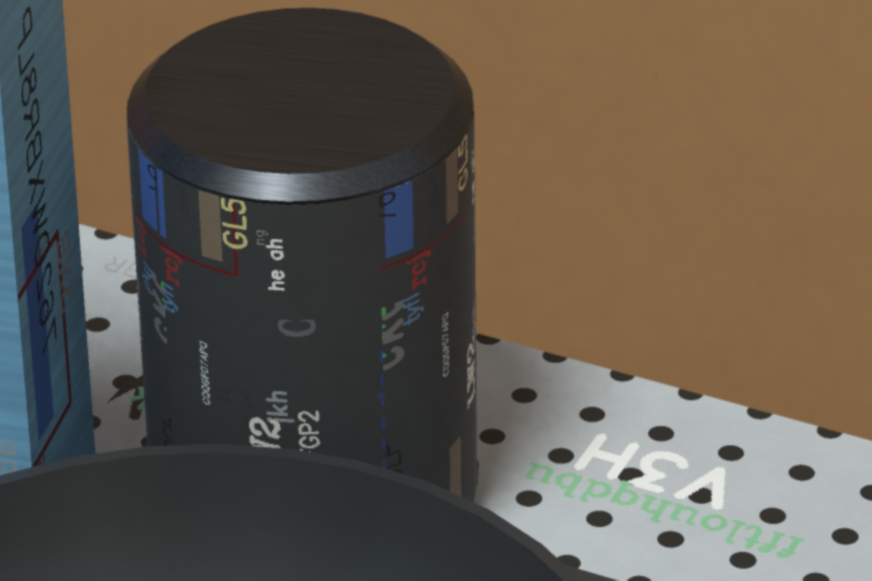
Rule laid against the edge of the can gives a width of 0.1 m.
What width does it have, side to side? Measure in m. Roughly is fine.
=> 0.1 m
